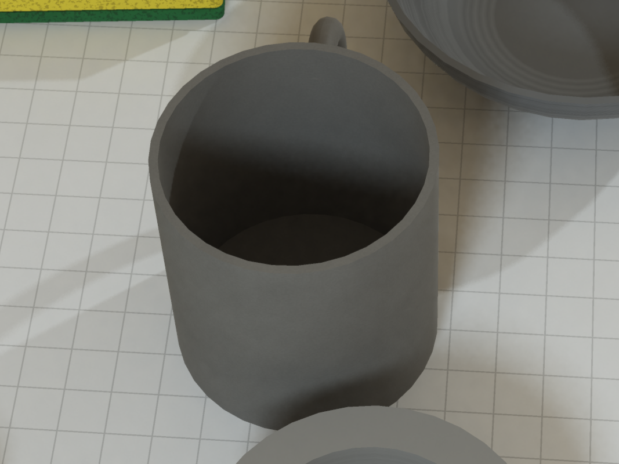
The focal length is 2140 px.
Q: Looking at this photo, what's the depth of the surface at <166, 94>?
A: 81 centimeters
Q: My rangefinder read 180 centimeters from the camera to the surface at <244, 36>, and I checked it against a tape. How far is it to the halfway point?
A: 90 centimeters
